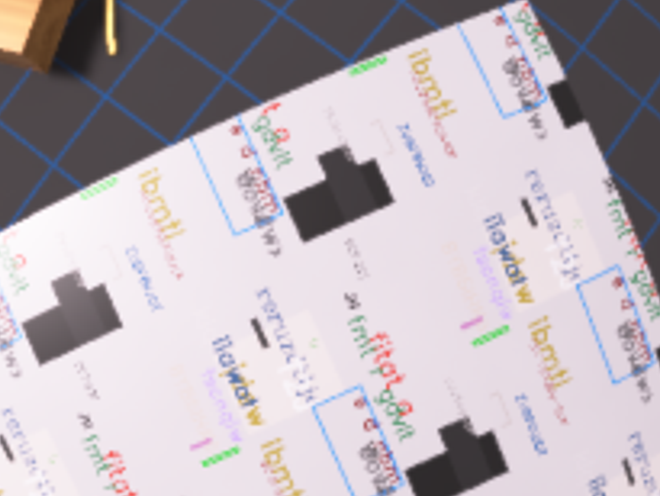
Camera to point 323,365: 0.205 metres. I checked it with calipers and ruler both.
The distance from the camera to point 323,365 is 0.205 metres.
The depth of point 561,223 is 0.209 metres.
